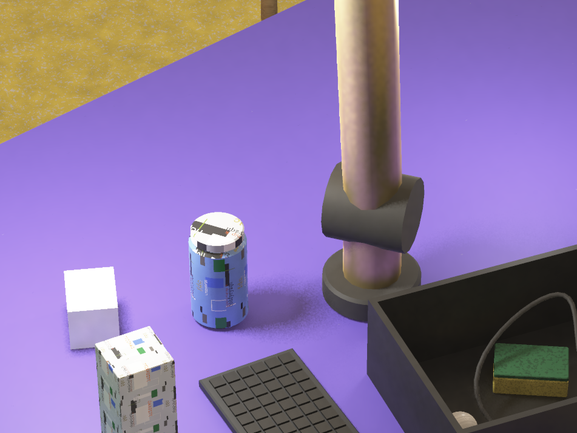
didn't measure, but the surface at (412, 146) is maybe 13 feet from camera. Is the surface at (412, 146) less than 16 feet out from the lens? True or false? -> true
